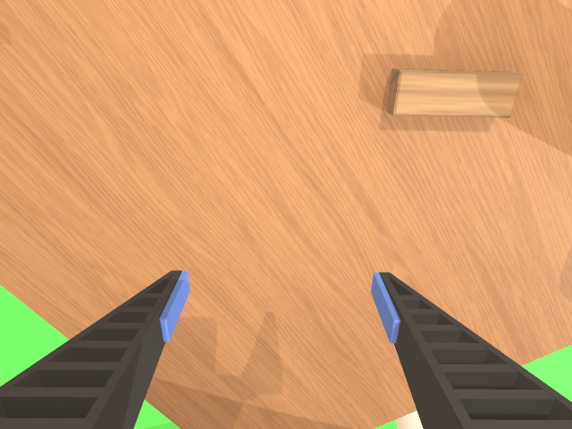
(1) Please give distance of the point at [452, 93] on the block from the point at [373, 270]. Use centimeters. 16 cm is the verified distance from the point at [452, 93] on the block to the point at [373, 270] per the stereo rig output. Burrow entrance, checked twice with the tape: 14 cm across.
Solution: 16
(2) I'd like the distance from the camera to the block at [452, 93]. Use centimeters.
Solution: 23.9
